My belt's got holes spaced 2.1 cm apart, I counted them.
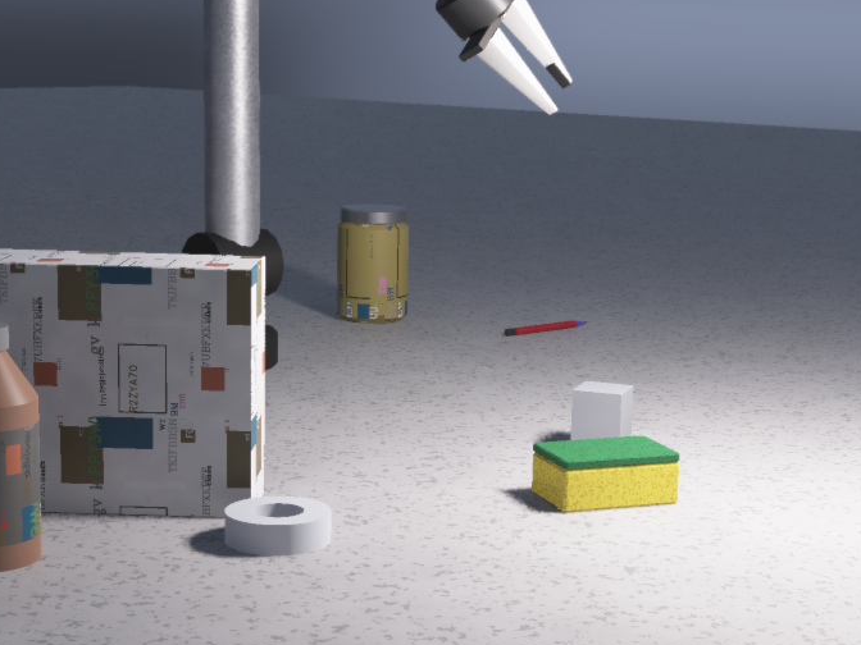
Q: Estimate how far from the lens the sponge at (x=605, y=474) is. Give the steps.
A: Actual size ≈ 9.8 cm
Edge pixels: (532, 478), (678, 469)
Size in the image = √((678 − 532)² + (478 − 469)²) = 146 px
Focal length ≈ 1780 px
Depth = focal length × actual size ÷ size in the image = 1780 × 9.8 ÷ 146 = 119.5 cm
